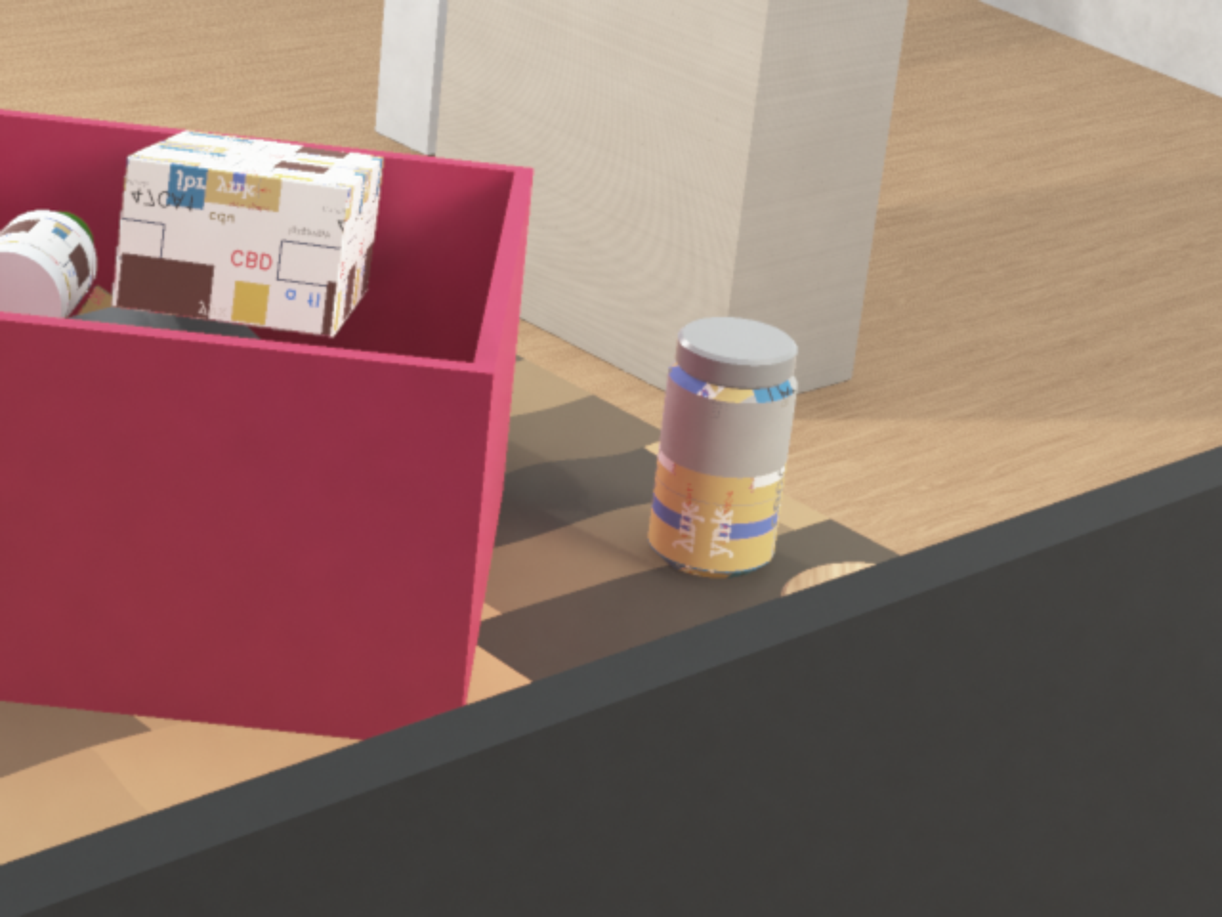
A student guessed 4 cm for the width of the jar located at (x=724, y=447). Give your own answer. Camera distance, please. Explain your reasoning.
Physical size ≈ 5.9 cm
Opposite edges: (660, 438), (785, 456)
Apparent size = √((785 - 660)² + (456 - 438)²) = 126 px
Focal length ≈ 2810 px
Depth = focal length · physical size / apparent size = 2810 · 5.9 / 126 = 131.6 cm
